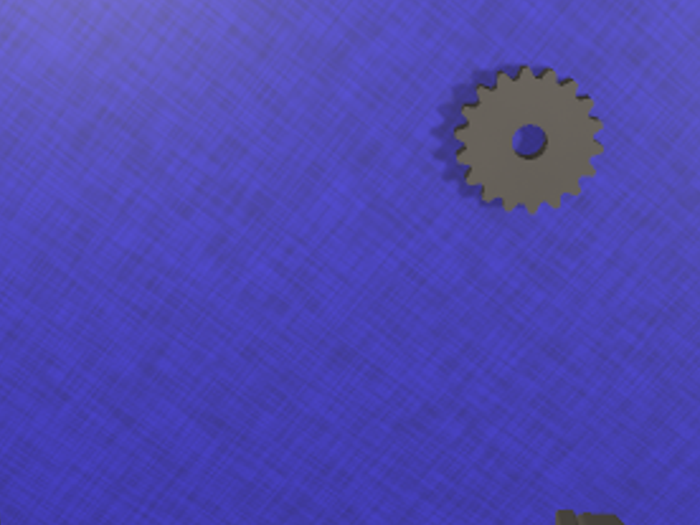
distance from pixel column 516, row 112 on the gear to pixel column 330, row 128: 6.8cm
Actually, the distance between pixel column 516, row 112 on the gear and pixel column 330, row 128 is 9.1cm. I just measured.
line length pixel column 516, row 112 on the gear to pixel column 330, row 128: 9.1cm
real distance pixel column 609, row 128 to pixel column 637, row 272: 7.7cm
